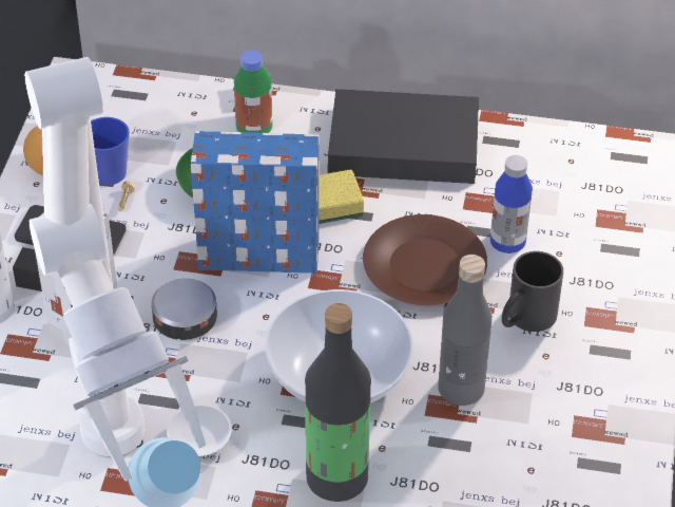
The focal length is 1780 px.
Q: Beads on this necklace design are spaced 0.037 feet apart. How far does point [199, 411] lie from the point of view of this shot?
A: 7.3 feet.
